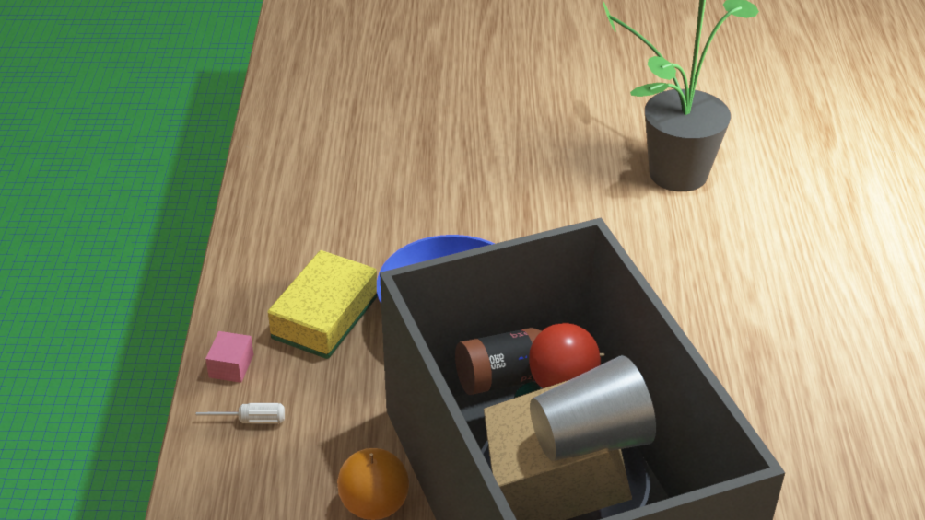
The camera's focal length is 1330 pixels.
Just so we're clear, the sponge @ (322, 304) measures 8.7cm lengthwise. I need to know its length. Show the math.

Actual size ~ 8.7 cm (from the question)
There's nothing to calculate: the length is 8.7 cm.
